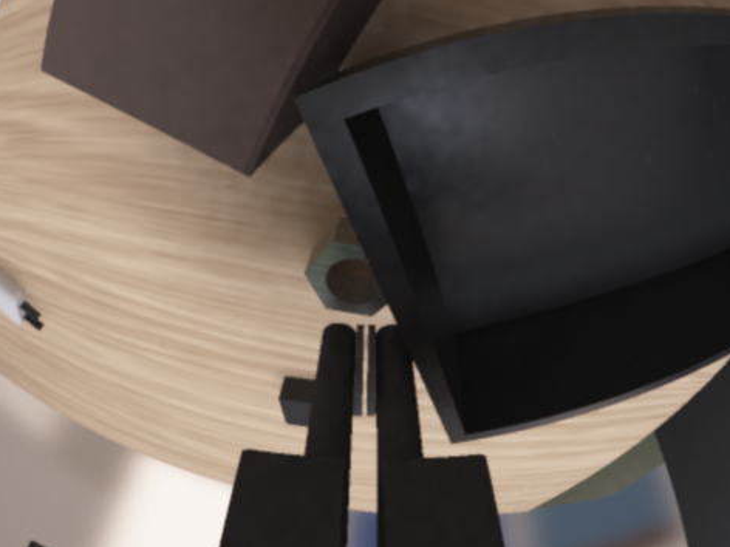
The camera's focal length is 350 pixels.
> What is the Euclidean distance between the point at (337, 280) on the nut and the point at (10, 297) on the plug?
approximately 21.8 cm
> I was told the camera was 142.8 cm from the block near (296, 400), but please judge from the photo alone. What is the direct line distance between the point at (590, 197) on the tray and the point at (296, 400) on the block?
approximately 14 cm
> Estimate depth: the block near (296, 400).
approximately 14.7 cm
